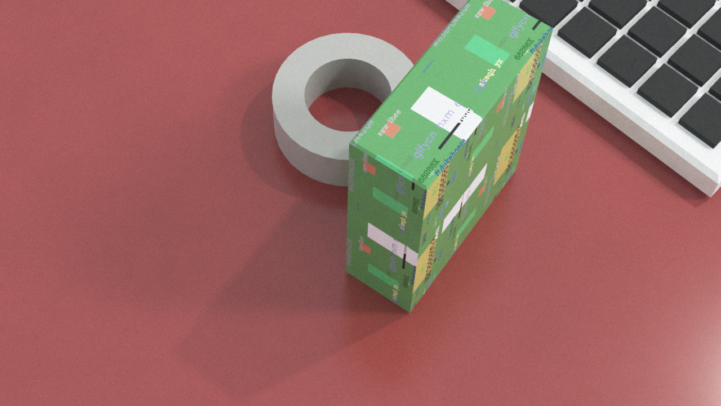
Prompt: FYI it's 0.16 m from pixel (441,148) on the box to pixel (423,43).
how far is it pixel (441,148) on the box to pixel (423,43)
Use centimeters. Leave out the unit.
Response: 16

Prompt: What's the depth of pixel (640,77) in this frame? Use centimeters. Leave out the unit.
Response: 54.2

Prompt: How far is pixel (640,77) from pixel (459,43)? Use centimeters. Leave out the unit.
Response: 13.5

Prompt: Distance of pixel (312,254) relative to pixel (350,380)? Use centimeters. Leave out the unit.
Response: 5.9

